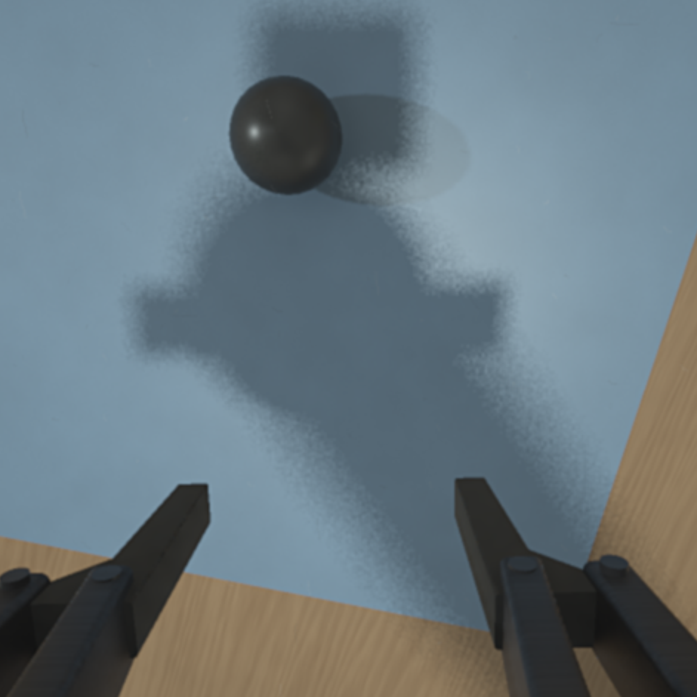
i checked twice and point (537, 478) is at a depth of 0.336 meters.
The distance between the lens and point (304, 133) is 0.257 meters.
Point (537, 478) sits 0.336 meters from the camera.
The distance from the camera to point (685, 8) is 0.284 meters.
